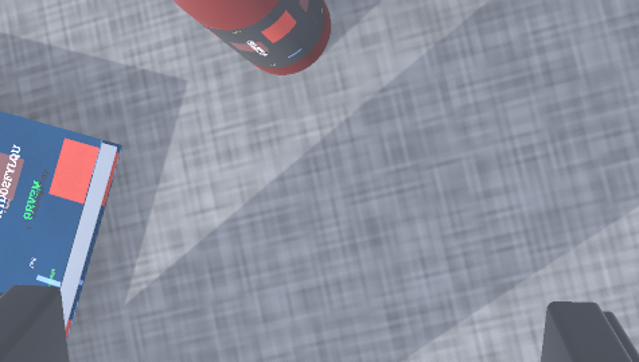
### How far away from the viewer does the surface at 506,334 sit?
33.8 centimetres

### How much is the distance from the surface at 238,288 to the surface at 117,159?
8.8 centimetres

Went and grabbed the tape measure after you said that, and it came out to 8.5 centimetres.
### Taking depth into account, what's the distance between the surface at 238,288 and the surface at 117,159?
8.5 centimetres

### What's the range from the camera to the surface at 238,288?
35.4 centimetres

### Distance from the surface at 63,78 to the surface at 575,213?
24.7 centimetres

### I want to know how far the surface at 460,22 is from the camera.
34.3 centimetres

